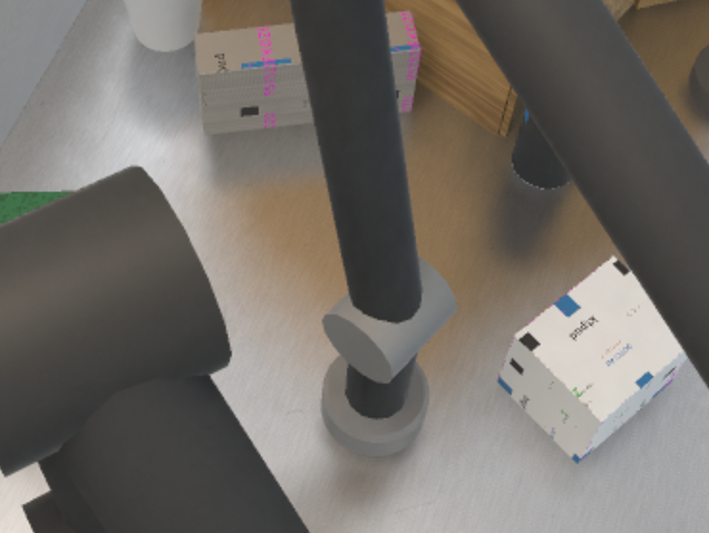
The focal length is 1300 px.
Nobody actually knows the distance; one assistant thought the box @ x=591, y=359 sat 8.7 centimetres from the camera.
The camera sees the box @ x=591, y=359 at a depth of 89.4 centimetres.
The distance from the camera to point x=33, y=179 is 103.2 centimetres.
